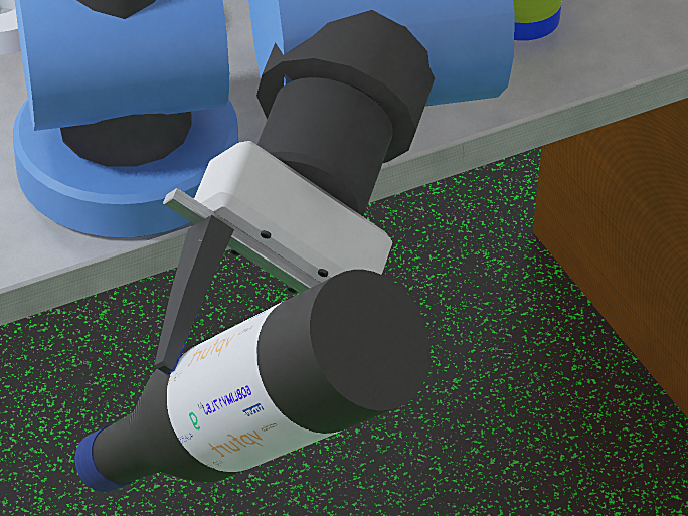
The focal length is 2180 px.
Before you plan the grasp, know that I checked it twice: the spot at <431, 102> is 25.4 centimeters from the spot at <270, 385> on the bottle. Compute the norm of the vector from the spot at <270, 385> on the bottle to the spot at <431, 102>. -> That's given as 25.4 centimeters.
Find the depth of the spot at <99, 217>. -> 130.3 centimeters from the camera.
